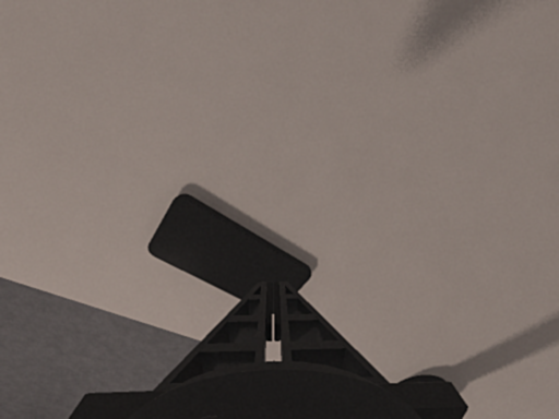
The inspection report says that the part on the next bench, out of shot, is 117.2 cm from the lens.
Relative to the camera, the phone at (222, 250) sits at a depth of 18.7 cm.
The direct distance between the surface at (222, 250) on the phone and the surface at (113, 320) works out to 159.8 cm.
